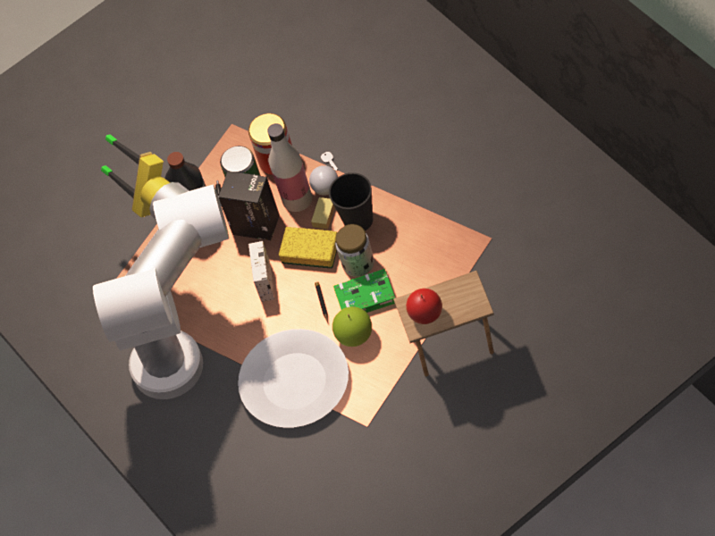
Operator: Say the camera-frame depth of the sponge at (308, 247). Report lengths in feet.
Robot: 12.8 ft
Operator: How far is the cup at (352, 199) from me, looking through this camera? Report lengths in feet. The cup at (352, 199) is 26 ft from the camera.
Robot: 26 ft
